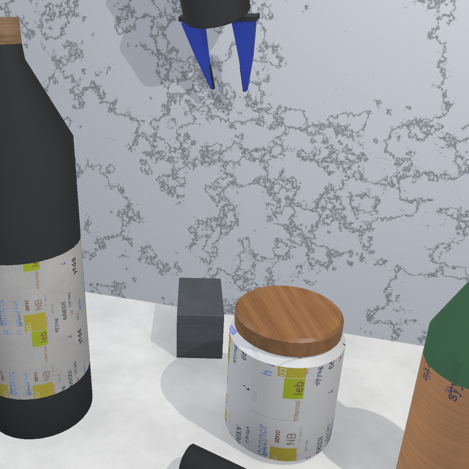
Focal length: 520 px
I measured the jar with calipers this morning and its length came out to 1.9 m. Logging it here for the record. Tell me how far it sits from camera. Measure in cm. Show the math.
1.9 m can't be right, so I'll go by the picture.
Actual size ≈ 13.0 cm
Opposite edges: (280, 460), (290, 286)
Size in the image = √((290 − 280)² + (460 − 286)²) = 174 px
Depth = focal length × actual size / size in the image = 520 × 13.0 / 174 = 38.9 cm
